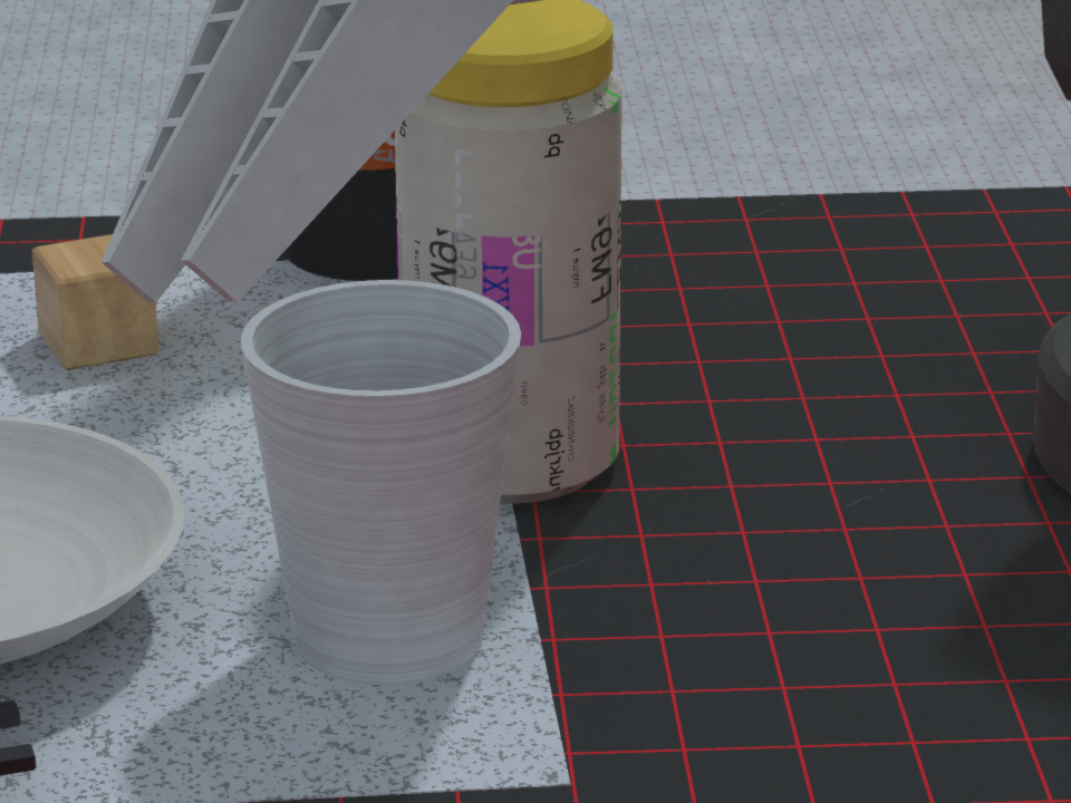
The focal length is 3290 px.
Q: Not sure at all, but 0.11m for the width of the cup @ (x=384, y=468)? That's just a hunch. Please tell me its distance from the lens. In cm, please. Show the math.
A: True size ≈ 6.1 cm
Opposite edges: (266, 482), (501, 482)
Size in the image = 501 - 266 = 235 px
Distance from the camera = focal length · true size / size in the image = 3290 · 6.1 / 235 = 85.4 cm
